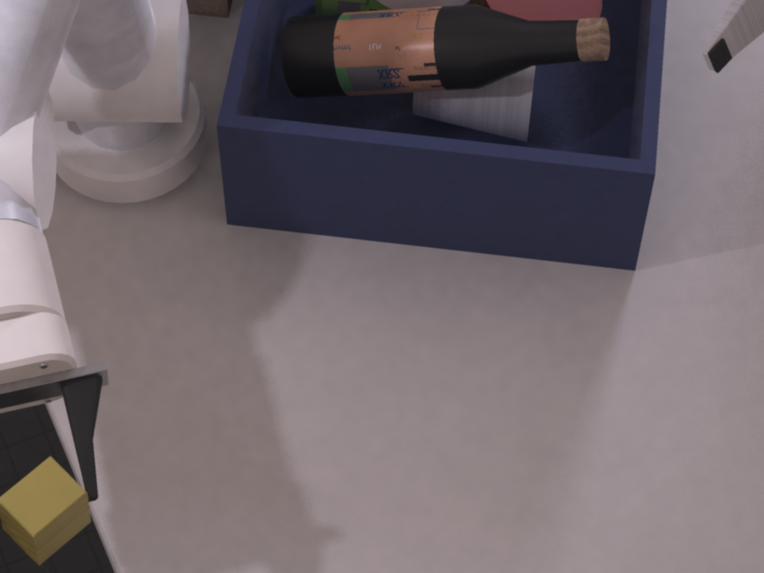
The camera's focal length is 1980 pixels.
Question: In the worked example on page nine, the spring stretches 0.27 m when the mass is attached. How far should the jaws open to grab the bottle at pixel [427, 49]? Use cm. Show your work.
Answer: Depth ≈ 140.1 cm
Edge pixels: (443, 6), (448, 90)
Span in the image = √((448 - 443)² + (90 - 6)²) = 84 px
True span = depth · span in the image / focal length = 140.1 · 84 / 1980 = 5.9 cm
